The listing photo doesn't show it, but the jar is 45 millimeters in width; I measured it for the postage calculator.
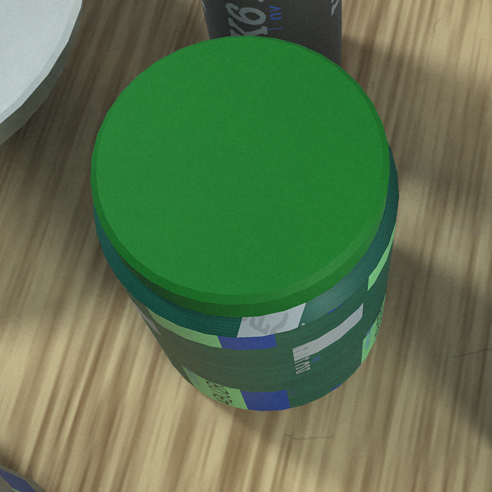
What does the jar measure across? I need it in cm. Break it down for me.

Real size = 4.5 cm (your figure)
No estimate is needed, so the answer is 4.5 cm.
